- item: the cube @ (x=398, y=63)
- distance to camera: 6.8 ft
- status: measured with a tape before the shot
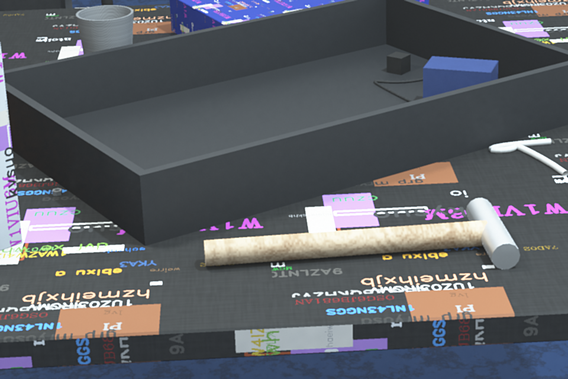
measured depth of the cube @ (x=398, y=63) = 6.8 ft
